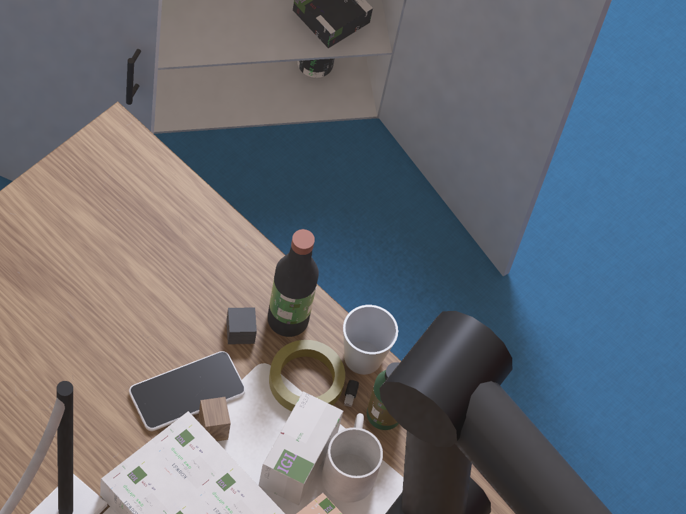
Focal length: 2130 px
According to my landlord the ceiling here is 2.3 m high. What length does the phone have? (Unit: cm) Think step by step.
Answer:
Depth ≈ 296.6 cm
Endpoints: (137, 410), (236, 371)
Span in the image = √((236 − 137)² + (410 − 371)²) = 106 px
Physical span = depth × span in the image / focal length = 296.6 × 106 / 2130 = 14.8 cm
